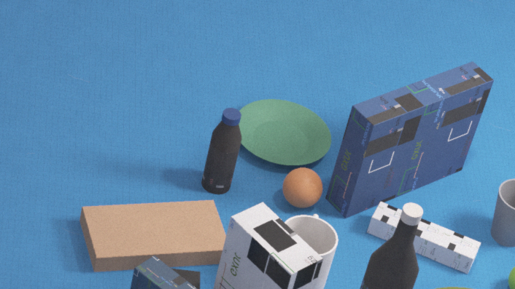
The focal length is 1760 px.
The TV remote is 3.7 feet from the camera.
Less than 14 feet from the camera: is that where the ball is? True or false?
True
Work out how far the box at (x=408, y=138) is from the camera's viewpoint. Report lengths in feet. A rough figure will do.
Approximately 10 feet
